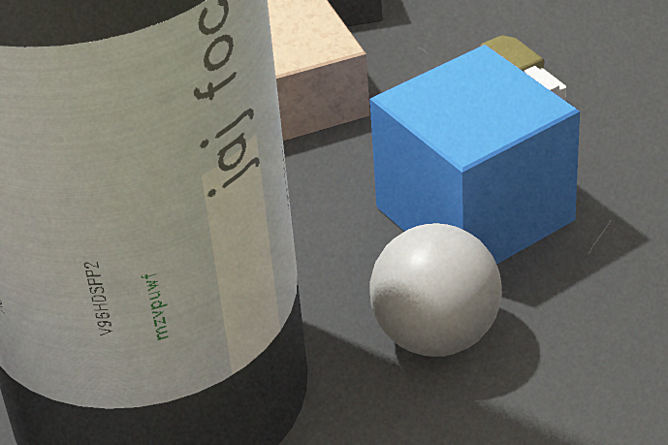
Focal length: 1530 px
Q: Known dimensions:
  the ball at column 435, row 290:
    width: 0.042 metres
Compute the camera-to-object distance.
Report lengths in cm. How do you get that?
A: True size = 4.2 cm (given)
Endpoints: (370, 290), (500, 290)
Size in the image = 500 - 370 = 130 px
Depth = focal length × true size / size in the image = 1530 × 4.2 / 130 = 49.4 cm
